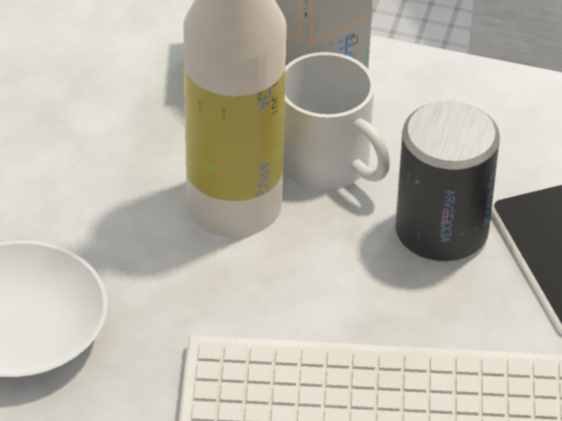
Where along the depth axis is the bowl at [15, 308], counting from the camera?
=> 171 cm
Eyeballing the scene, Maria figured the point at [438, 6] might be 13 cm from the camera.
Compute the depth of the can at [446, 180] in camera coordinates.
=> 169 cm
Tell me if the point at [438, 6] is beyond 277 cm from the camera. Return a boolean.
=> true
